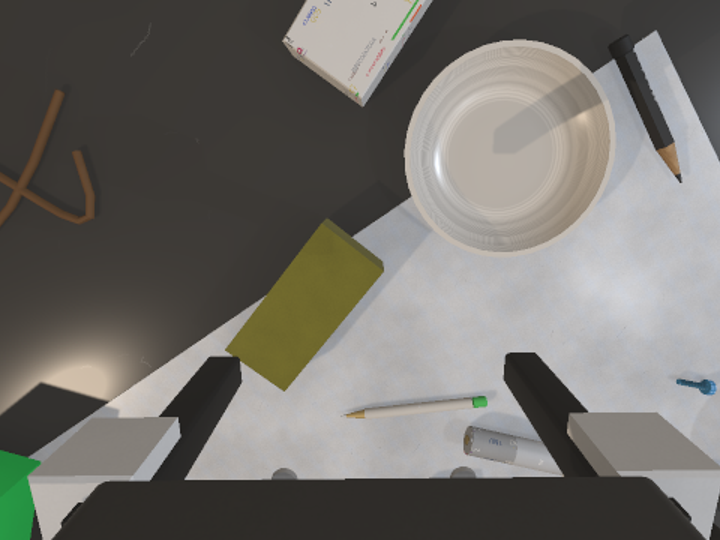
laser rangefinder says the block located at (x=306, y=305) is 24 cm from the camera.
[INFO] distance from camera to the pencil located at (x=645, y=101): 22.2 cm
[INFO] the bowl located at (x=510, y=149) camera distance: 23.6 cm
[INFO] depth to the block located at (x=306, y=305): 24 cm
